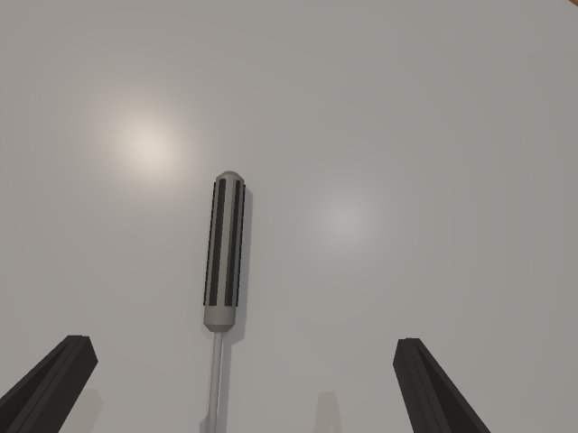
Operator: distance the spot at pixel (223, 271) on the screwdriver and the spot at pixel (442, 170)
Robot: Around 11.3 cm.
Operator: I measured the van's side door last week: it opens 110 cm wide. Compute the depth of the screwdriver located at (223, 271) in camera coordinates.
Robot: Around 14 cm.
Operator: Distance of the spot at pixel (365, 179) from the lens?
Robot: Around 16.6 cm.
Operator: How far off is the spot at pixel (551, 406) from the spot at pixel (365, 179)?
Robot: Around 12 cm.
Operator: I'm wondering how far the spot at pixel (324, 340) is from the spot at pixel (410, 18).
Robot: Around 17.5 cm.
